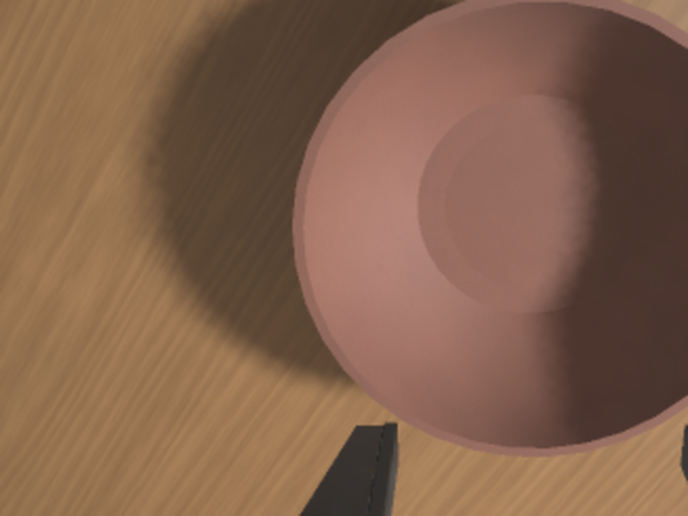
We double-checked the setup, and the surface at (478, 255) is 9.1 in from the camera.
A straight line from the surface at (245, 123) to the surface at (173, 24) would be 1.2 in long.
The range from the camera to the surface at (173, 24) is 9 in.
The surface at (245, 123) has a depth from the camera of 9.2 in.
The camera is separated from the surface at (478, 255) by 9.1 in.
